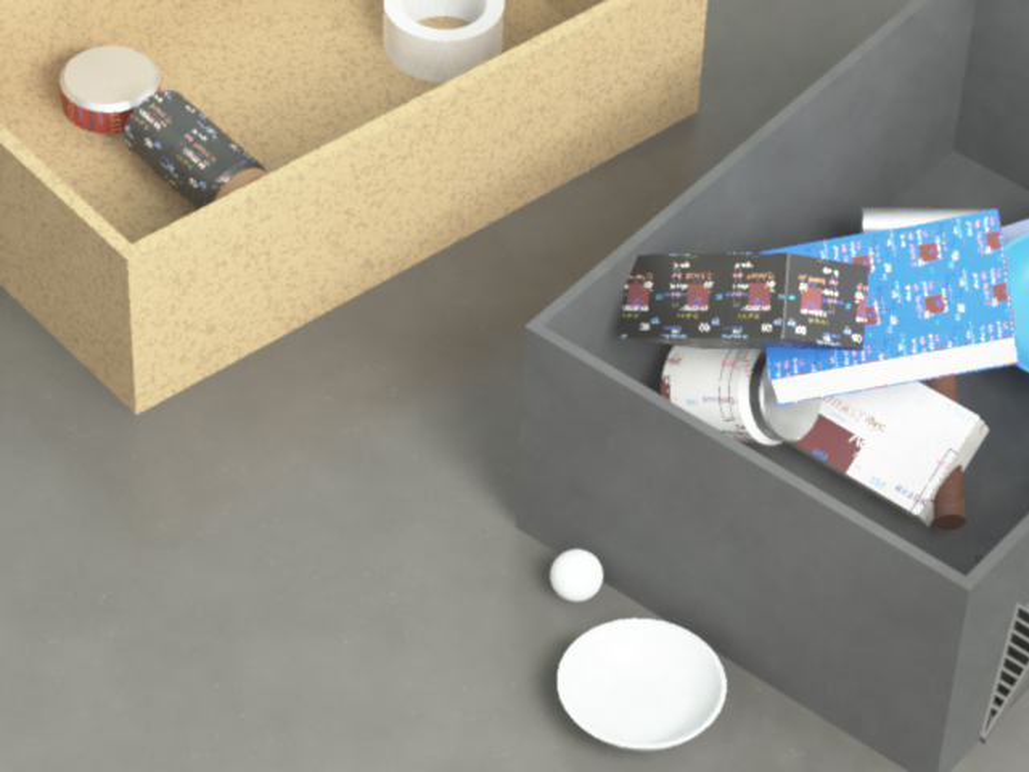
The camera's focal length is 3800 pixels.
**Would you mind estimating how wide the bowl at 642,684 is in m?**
Around 0.12 meters.

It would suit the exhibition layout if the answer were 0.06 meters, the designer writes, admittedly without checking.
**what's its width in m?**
Around 0.12 meters.

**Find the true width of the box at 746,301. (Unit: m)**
Around 0.07 meters.

